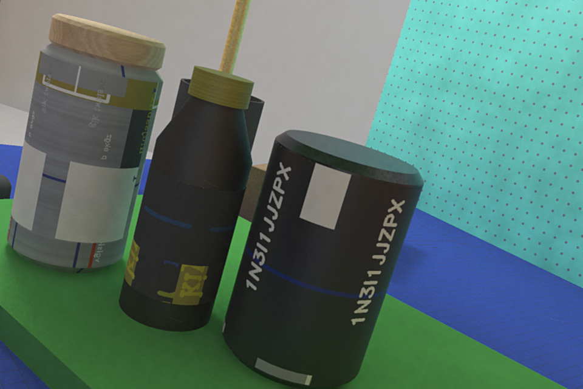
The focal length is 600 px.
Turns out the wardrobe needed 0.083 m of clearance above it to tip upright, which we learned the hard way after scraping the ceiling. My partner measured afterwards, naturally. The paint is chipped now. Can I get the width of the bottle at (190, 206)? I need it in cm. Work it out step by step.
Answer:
Depth ≈ 29.4 cm
Opposite edges: (145, 189), (238, 212)
Size in pixels = √((238 - 145)² + (212 - 189)²) = 96 px
True size = depth × size in pixels / focal length = 29.4 × 96 / 600 = 4.7 cm
